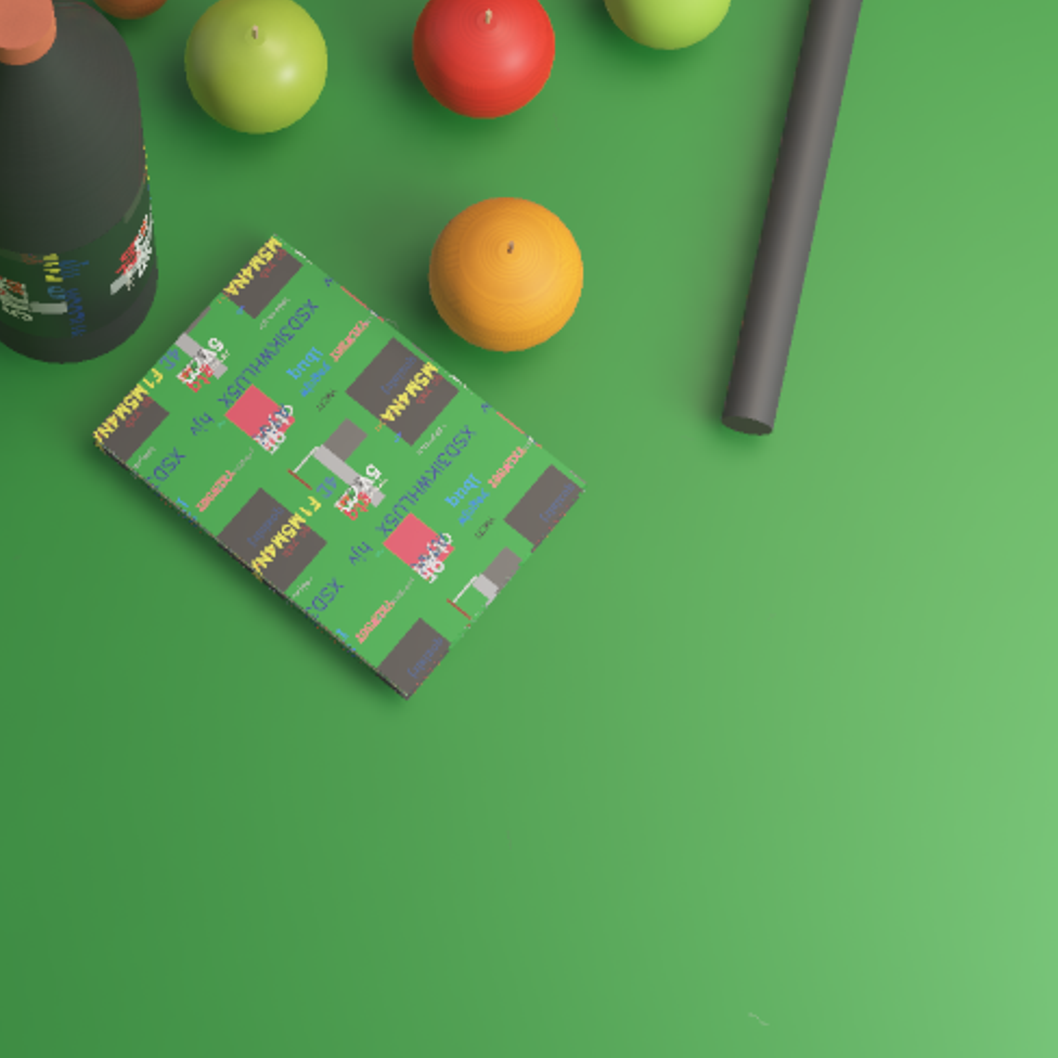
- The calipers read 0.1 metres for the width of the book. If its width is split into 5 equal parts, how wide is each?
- 0.02 metres
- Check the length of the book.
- 0.15 metres
